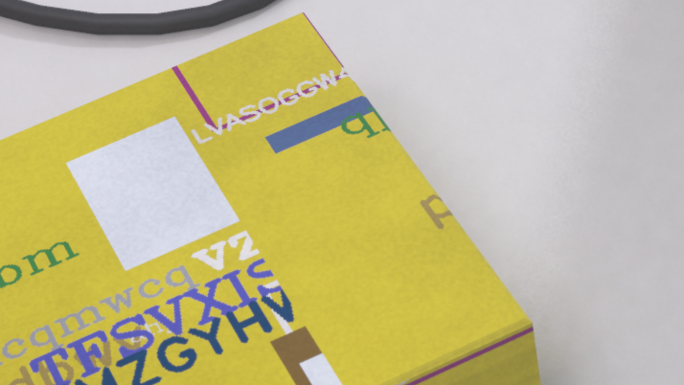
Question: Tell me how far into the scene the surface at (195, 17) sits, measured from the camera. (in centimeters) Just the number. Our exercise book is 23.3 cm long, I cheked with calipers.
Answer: 40.7

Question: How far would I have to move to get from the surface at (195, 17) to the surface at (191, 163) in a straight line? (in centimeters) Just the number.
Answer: 6.2

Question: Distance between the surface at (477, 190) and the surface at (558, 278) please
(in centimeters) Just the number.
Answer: 2.5

